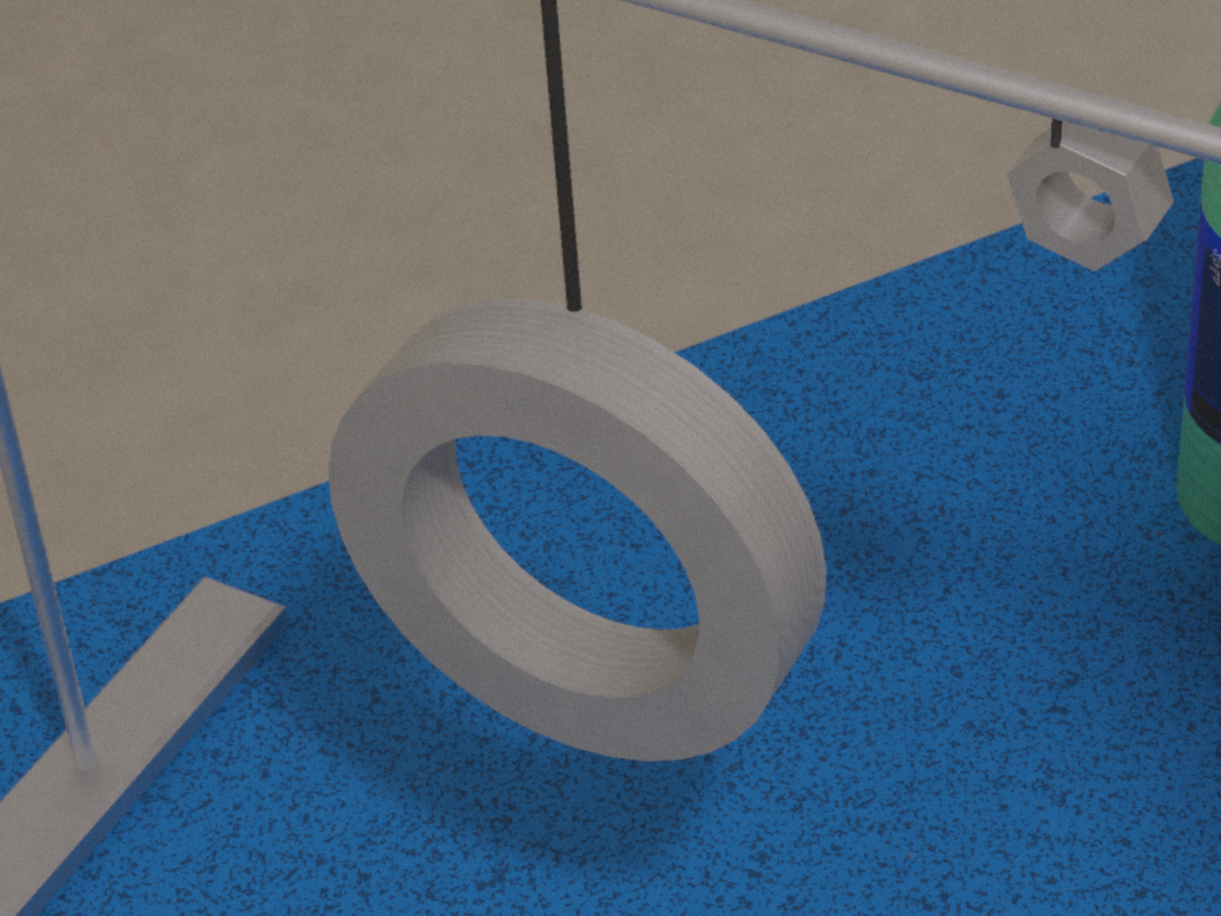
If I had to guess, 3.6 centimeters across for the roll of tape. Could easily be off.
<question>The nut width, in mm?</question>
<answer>29 millimetres.</answer>
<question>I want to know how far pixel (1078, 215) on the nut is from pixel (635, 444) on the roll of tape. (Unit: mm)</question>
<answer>113 millimetres.</answer>
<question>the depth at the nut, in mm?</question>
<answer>599 millimetres.</answer>
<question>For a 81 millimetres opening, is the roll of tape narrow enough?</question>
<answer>Nope.</answer>
